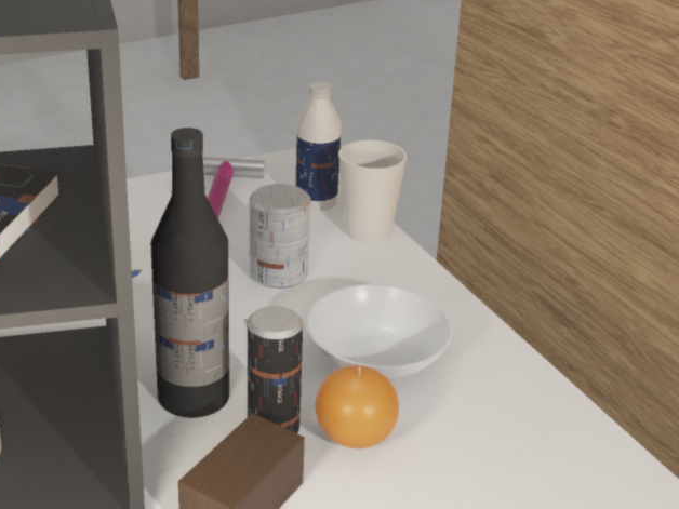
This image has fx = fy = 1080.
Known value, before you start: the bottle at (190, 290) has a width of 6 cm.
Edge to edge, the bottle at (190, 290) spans 6 cm.
